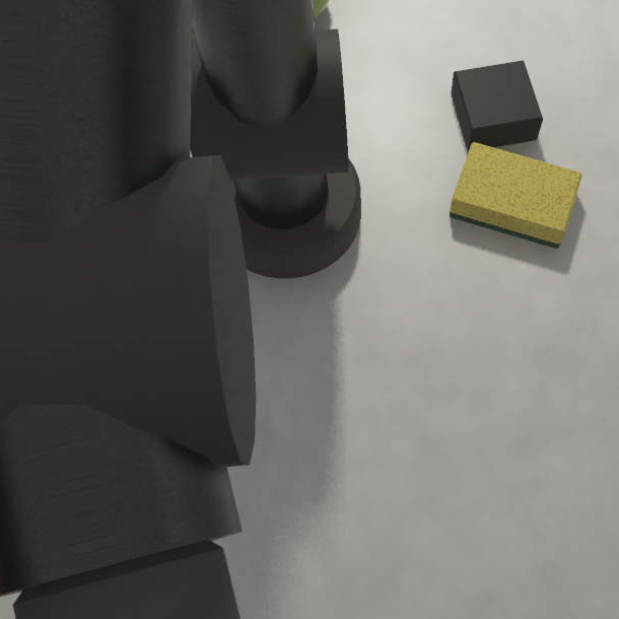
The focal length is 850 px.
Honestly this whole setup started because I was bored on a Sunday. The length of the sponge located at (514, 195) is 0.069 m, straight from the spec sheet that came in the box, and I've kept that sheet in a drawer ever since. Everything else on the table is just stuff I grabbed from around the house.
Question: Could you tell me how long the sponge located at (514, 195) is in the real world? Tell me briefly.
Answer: 0.069 m.

